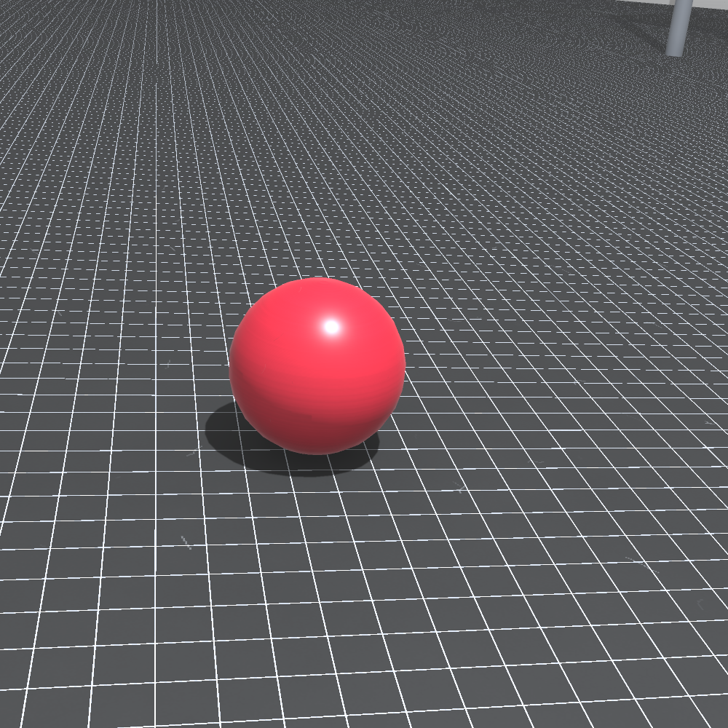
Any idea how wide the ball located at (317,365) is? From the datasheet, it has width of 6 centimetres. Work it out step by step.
Real size = 6.0 cm (from the question)
So the width is 6.0 cm.
